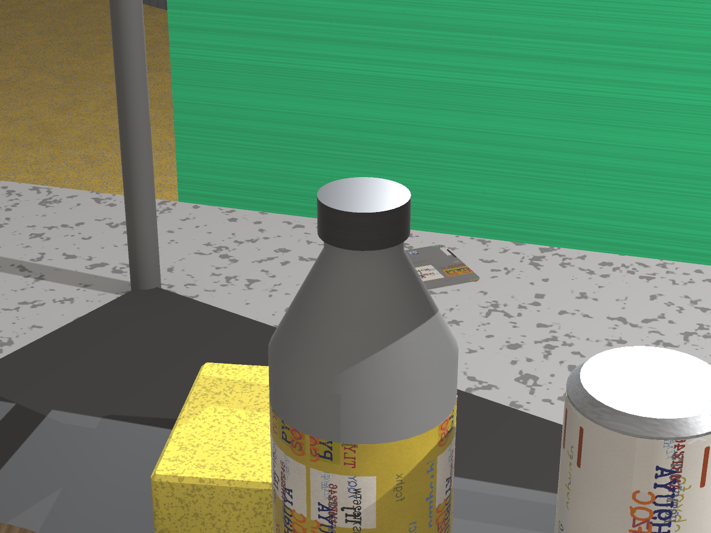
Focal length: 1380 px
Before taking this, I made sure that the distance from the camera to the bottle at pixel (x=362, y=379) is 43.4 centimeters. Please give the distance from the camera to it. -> 43.4 centimeters
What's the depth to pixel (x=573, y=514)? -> 43.5 centimeters
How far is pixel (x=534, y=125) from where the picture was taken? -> 116.5 centimeters
